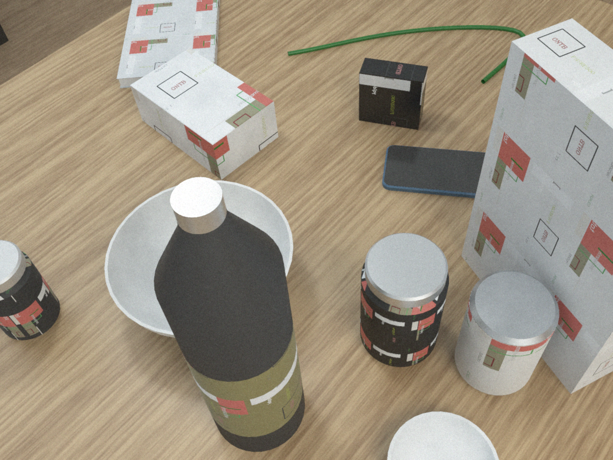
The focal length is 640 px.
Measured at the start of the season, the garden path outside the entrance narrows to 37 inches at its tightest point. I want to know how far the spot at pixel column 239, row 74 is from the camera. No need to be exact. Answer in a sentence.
That's 36 inches.
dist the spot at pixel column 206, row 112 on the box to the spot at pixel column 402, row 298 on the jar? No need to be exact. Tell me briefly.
Roughly 15 inches in a straight line.
